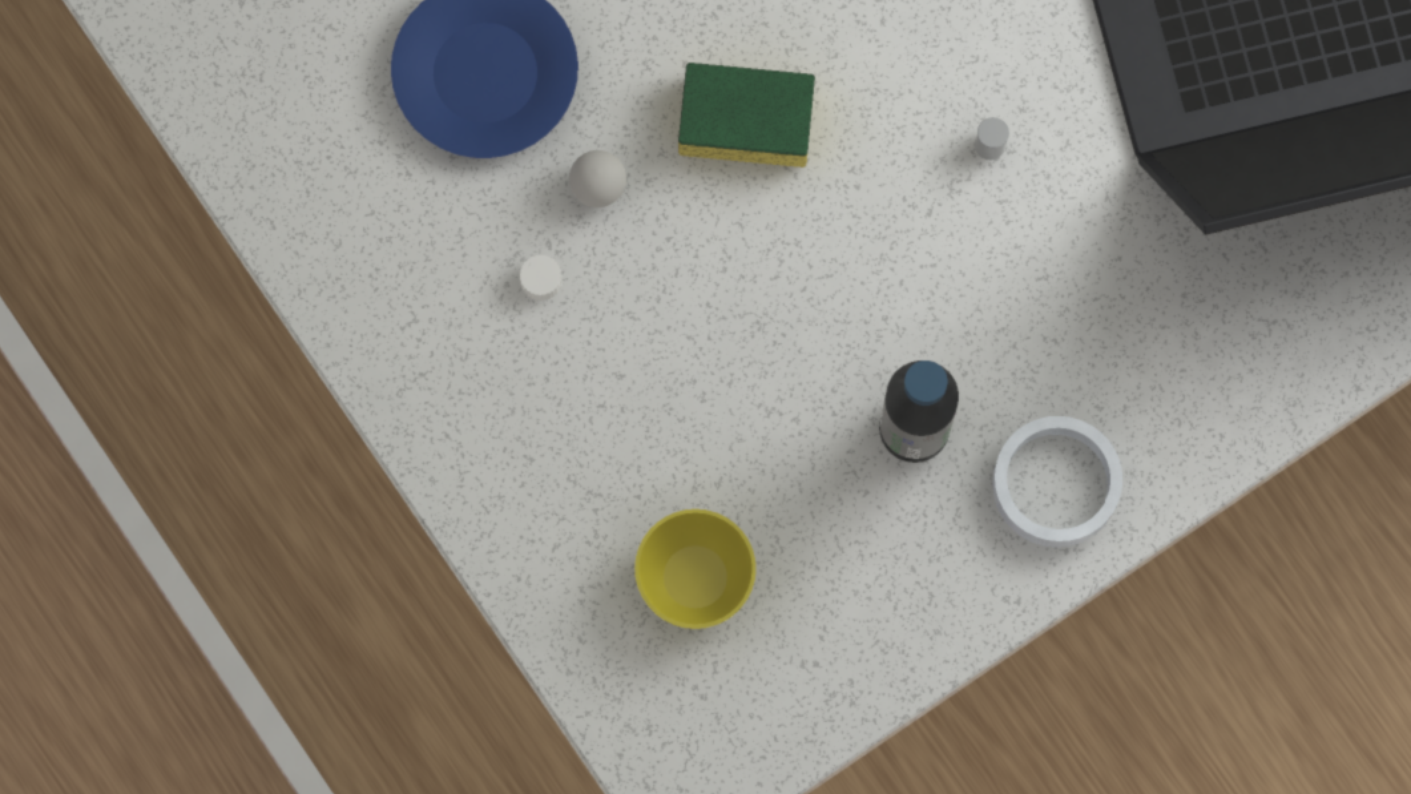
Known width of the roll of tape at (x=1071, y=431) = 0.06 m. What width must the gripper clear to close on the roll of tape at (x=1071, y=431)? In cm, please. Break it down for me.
Actual size = 6.0 cm, as given
Answer: 6.0 cm
